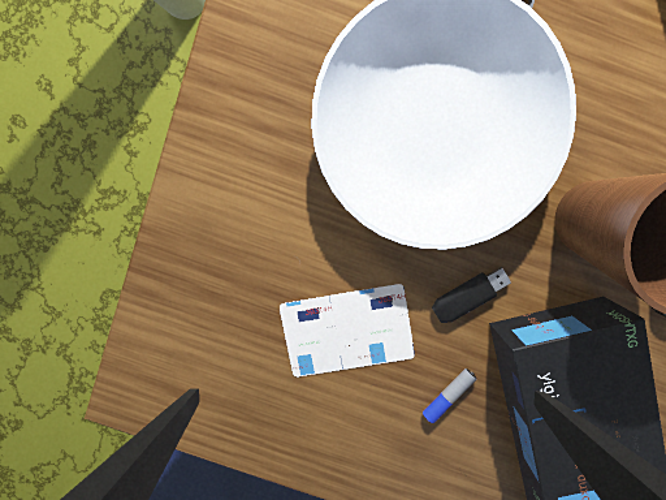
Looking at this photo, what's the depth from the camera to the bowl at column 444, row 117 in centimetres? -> 32 cm
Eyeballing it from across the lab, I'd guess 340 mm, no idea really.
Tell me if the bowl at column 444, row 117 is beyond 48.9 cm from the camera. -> no
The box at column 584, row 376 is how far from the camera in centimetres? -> 30.2 cm
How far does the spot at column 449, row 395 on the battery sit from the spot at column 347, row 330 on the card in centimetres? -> 8.2 cm
